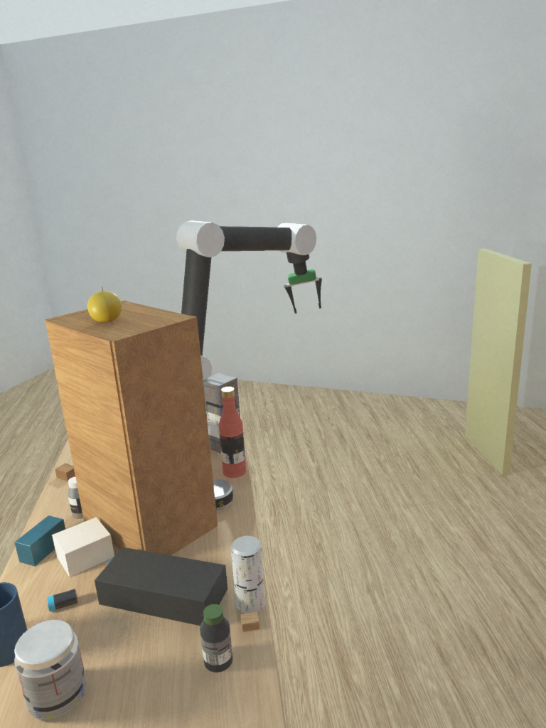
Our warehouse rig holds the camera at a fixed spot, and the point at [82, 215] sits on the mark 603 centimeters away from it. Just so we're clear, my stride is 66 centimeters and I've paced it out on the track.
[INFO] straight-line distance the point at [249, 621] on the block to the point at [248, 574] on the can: 11 centimeters
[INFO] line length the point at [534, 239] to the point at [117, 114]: 396 centimeters
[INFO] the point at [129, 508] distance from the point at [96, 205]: 508 centimeters
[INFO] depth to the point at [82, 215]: 603 centimeters
